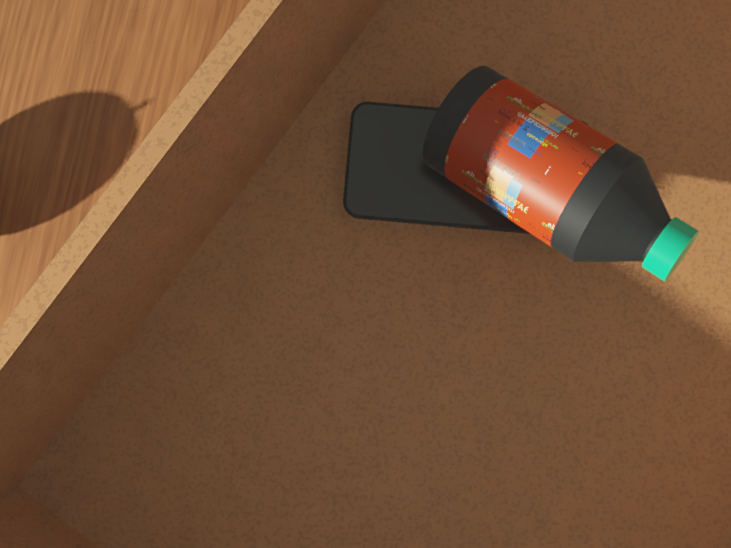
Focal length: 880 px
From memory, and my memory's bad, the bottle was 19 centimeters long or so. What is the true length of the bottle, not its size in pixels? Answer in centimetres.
14
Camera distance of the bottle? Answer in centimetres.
43
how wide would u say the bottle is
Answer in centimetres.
6
